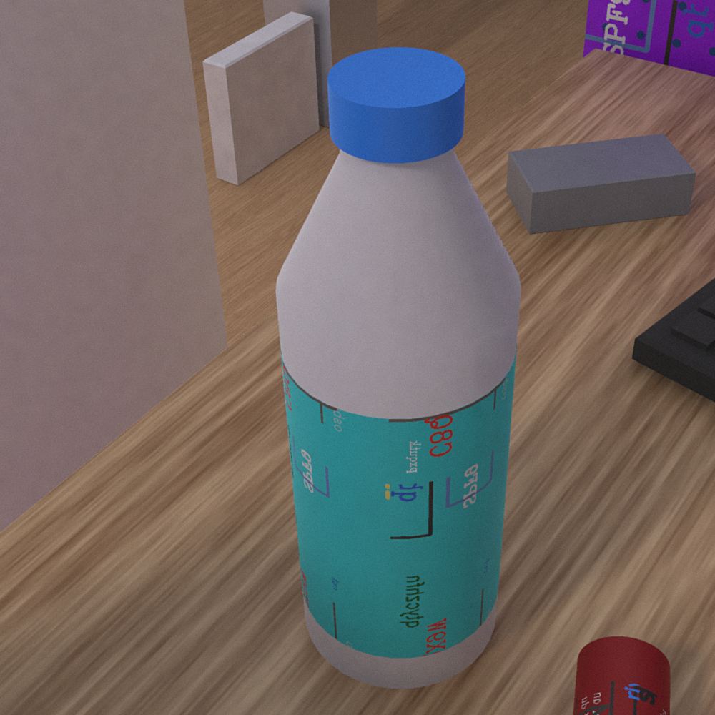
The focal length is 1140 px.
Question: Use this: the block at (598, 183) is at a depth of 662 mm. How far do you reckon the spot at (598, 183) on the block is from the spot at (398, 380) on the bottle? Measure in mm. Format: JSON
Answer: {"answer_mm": 365}

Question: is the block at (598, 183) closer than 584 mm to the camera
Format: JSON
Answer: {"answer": false}

